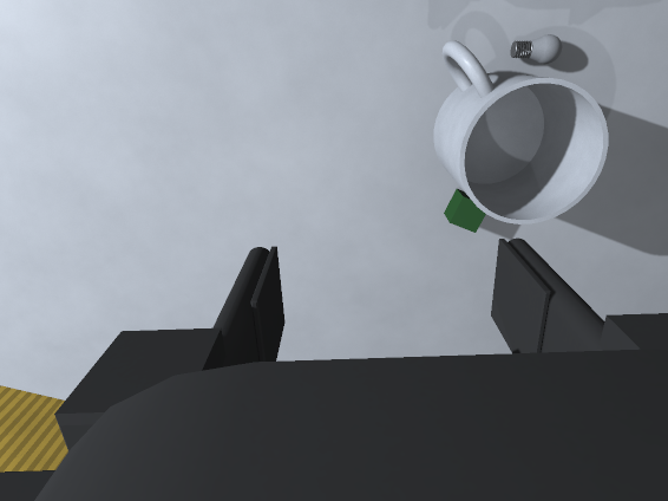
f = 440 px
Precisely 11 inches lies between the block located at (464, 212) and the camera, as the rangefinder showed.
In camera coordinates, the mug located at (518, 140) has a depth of 11 inches.
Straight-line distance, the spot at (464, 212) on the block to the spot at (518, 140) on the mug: 2 inches.
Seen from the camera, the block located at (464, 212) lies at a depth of 11 inches.
